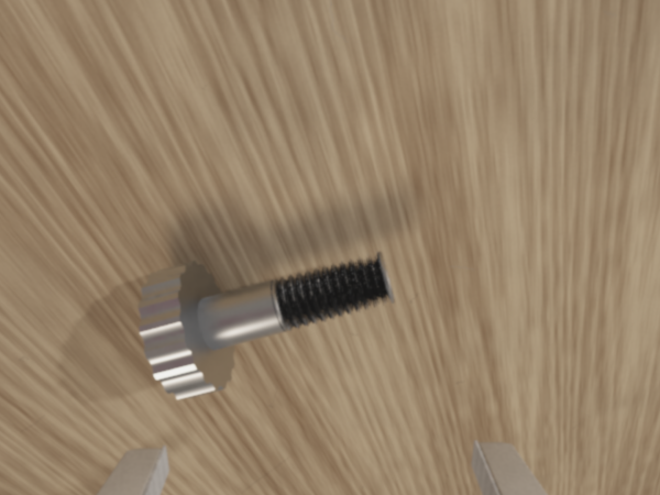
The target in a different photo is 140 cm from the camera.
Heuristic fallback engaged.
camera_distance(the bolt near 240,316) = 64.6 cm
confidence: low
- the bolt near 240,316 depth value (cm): 14
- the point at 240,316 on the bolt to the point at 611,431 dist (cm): 20.4
